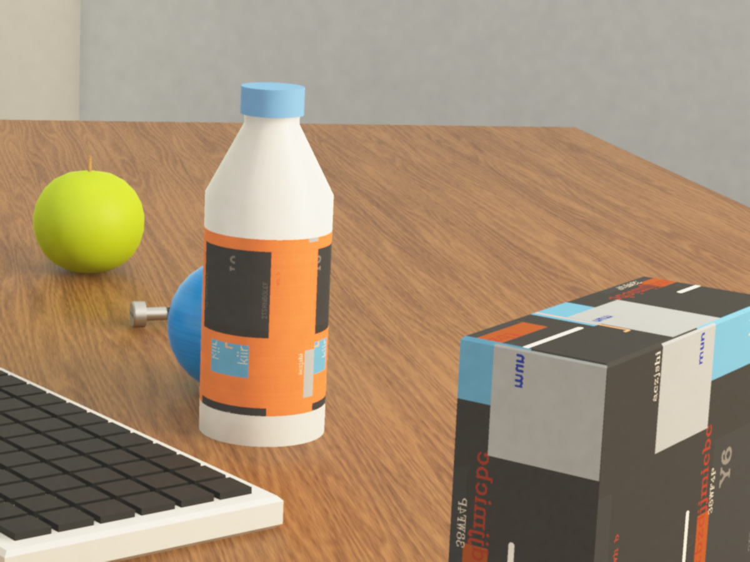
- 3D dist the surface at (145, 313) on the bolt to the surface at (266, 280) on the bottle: 9.7 inches
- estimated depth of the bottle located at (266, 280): 37 inches
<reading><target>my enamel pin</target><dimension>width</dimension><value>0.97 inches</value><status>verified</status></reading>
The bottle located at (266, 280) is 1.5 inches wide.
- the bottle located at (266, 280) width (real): 1.5 inches
